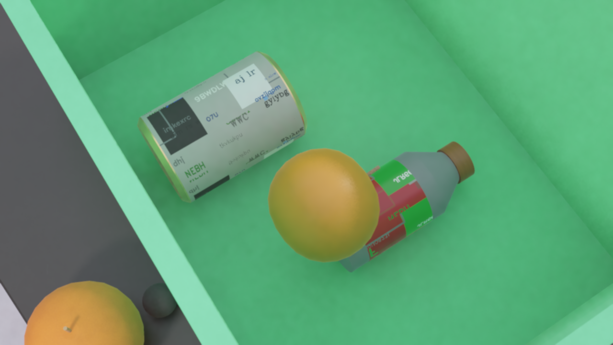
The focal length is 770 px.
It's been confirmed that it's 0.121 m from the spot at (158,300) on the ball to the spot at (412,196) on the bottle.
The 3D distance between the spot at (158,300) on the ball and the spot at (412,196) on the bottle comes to 0.121 m.
